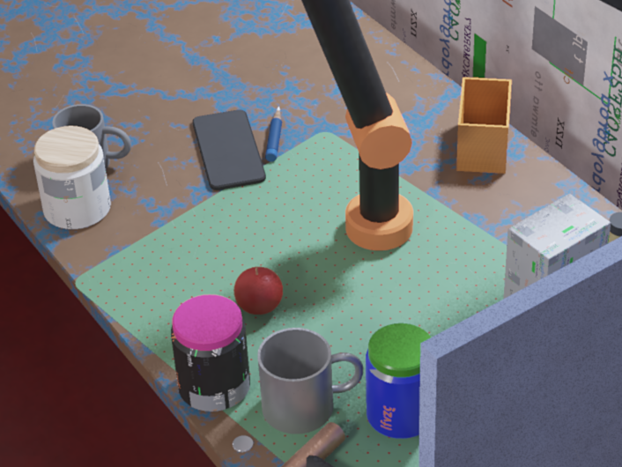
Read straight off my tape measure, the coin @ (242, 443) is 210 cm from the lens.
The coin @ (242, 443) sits 210 cm from the camera.
